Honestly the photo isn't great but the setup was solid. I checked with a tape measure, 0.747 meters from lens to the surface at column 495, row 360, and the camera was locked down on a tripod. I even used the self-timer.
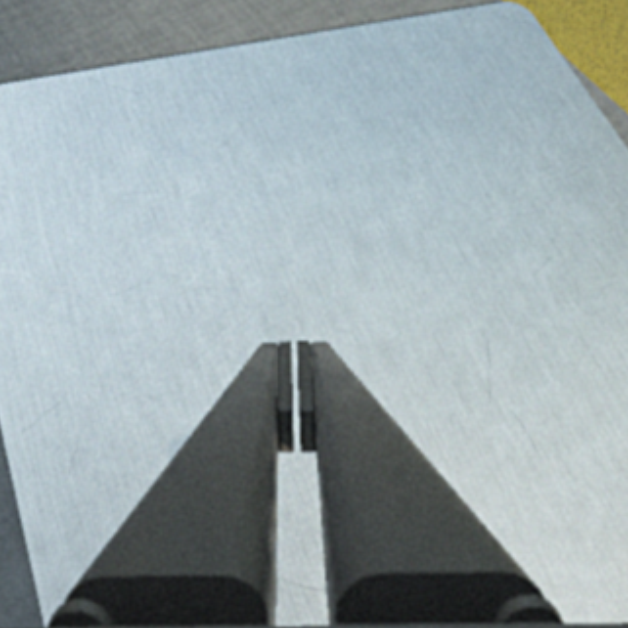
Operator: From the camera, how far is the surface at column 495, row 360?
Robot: Seen from the camera, the surface at column 495, row 360 lies at a depth of 0.747 meters.
